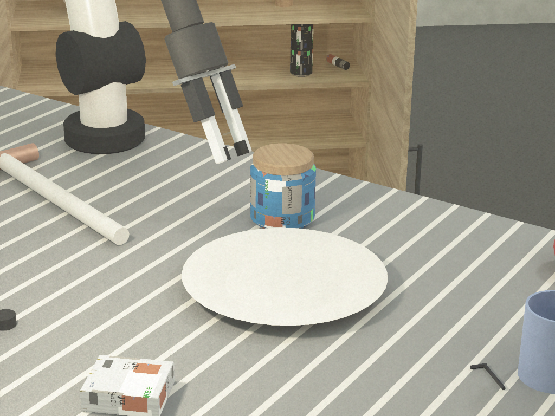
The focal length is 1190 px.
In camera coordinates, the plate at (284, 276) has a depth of 1.5 m.
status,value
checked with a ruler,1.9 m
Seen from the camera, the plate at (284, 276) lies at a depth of 1.9 m.
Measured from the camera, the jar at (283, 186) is 2.01 m away.
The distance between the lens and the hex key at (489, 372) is 1.66 m.
